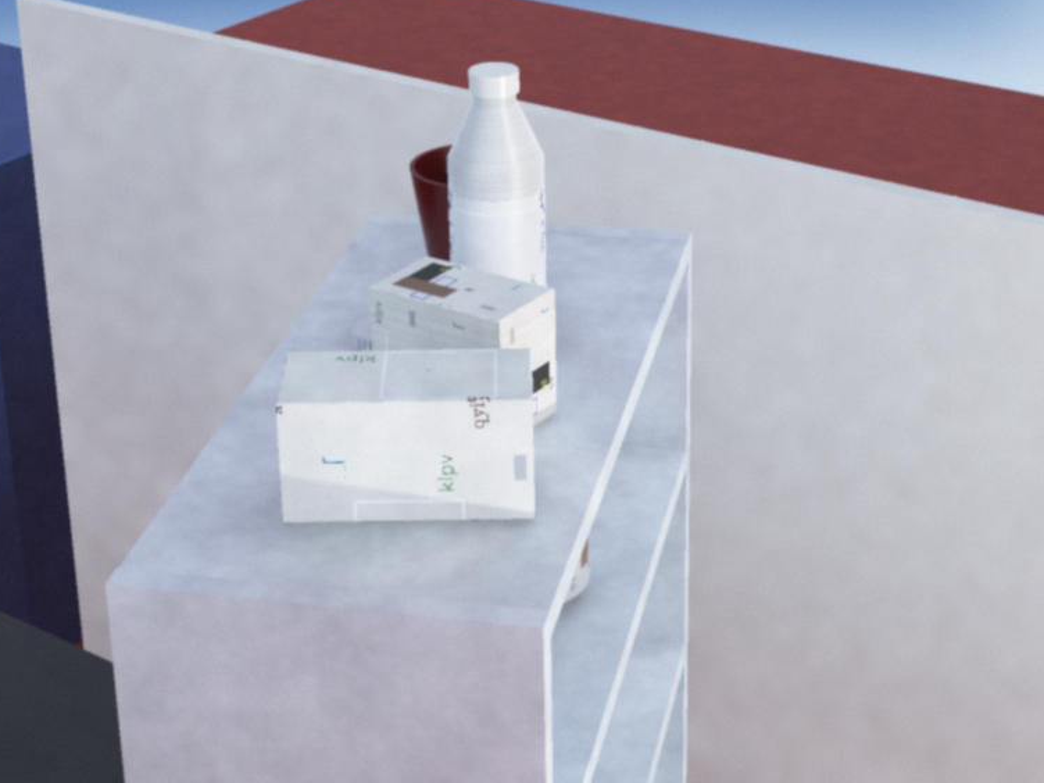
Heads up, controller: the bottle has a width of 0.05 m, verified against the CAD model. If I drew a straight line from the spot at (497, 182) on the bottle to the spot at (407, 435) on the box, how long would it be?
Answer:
0.19 m
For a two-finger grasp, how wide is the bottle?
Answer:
0.05 m
